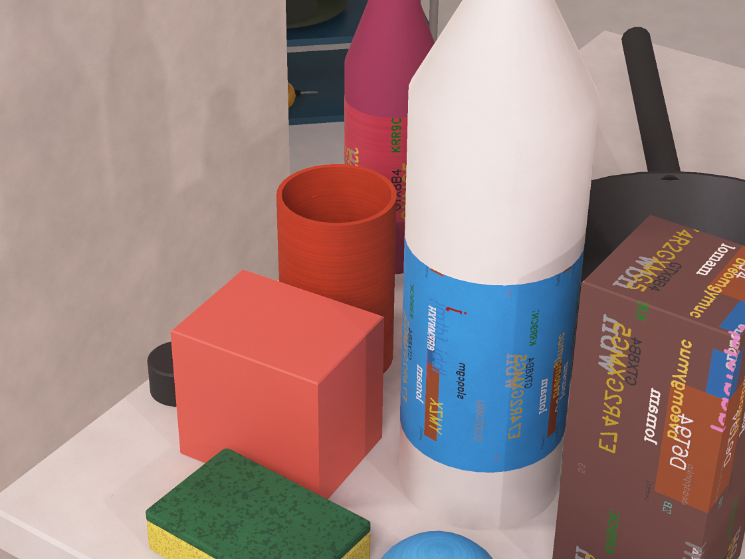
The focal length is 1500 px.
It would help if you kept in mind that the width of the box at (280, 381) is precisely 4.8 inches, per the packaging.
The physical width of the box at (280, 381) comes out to 4.8 inches.
